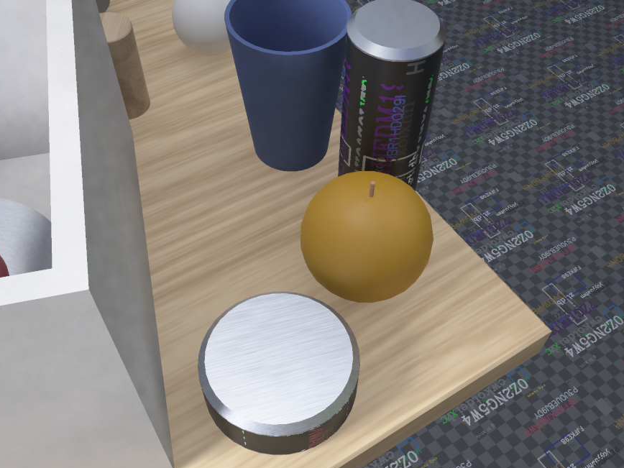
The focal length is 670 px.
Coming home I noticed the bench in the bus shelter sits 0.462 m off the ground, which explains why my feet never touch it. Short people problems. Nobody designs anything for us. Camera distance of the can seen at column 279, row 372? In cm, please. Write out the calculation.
Real size ≈ 8.2 cm
Endpoints: (198, 373), (359, 373)
Size in the image = 359 − 198 = 161 px
Distance from the camera = focal length × real size / size in the image = 670 × 8.2 / 161 = 34.1 cm
